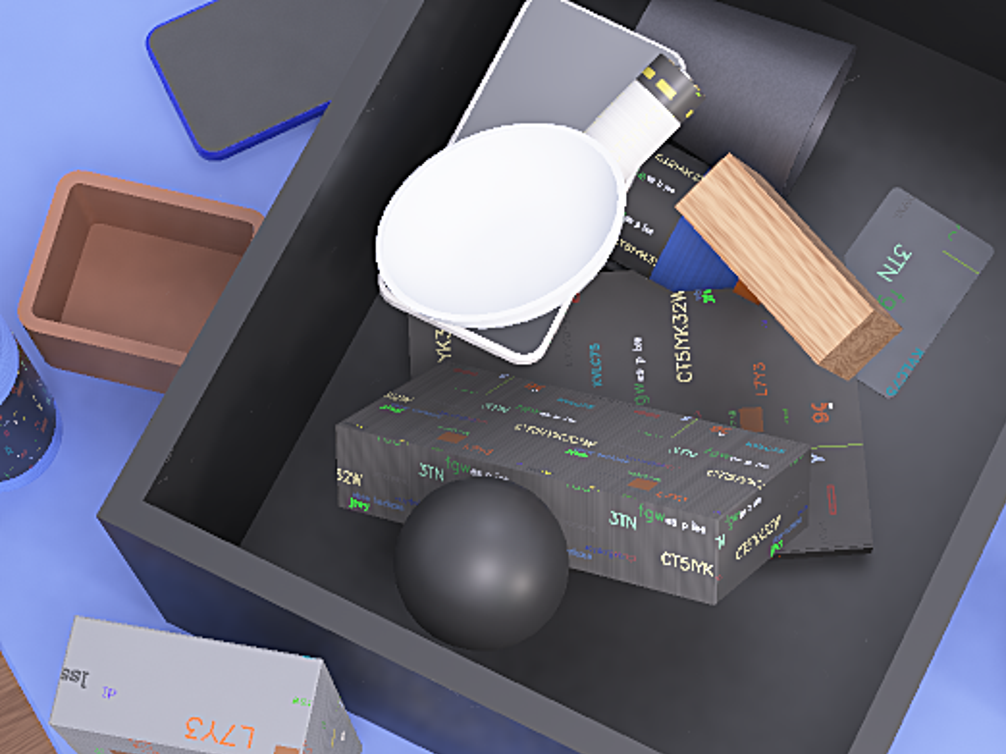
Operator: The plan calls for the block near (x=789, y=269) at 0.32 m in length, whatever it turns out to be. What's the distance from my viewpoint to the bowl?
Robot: 1.125 m
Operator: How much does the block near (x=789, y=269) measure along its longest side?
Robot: 0.099 m
